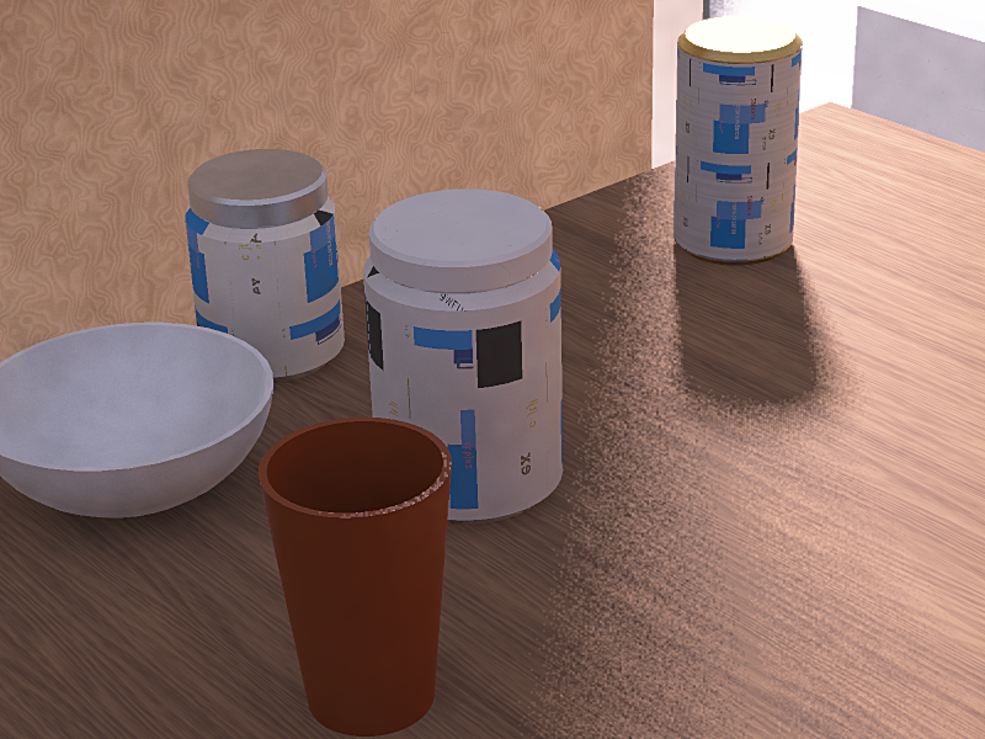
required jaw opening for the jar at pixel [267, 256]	2.8 inches
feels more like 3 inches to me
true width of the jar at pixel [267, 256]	2.8 inches
